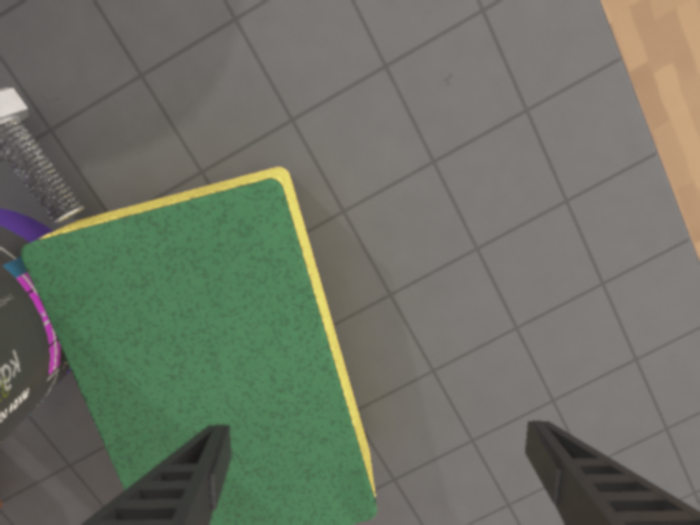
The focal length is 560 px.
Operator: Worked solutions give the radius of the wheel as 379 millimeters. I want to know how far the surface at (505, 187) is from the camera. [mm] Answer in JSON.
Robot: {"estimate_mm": 178}
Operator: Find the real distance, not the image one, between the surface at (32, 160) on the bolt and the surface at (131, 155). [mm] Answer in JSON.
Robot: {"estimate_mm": 27}
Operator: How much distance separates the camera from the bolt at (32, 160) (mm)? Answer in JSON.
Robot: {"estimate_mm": 158}
